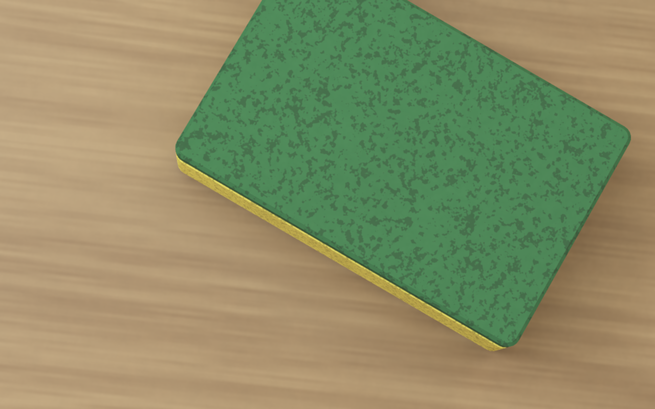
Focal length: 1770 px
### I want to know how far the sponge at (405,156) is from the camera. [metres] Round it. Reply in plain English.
Relative to the camera, the sponge at (405,156) sits at a depth of 0.45 m.

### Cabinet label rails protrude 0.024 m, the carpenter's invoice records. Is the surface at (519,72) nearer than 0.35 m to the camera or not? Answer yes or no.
no

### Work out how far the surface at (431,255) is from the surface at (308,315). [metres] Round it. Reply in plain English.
A string stretched from the surface at (431,255) to the surface at (308,315) would measure 0.04 m.

